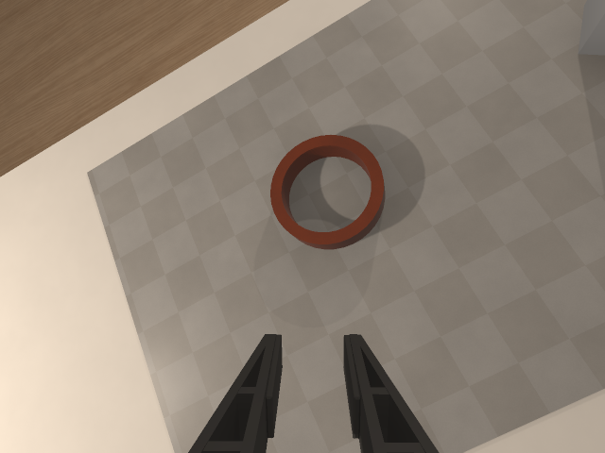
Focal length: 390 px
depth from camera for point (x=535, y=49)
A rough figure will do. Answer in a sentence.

It's roughly 33 centimeters from the lens.

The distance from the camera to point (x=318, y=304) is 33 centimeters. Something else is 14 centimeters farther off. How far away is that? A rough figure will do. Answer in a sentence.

That would be 47 centimeters.

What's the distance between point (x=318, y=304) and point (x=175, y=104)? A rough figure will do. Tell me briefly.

26 centimeters

